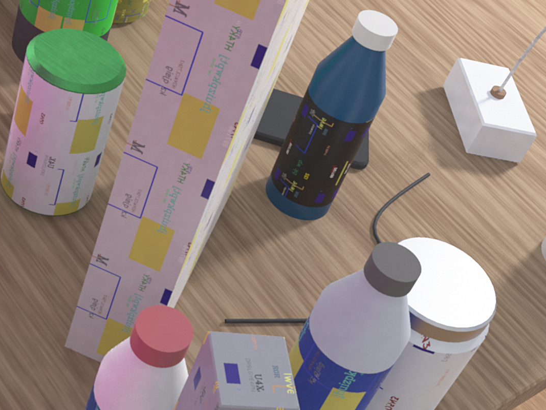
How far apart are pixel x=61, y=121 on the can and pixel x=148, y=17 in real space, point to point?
About 305 millimeters

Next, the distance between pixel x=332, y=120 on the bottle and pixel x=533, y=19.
About 532 millimeters

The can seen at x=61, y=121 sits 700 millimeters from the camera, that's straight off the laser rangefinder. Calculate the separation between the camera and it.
700 millimeters

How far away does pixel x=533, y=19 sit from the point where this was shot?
About 1227 millimeters

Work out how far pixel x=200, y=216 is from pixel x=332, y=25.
About 530 millimeters

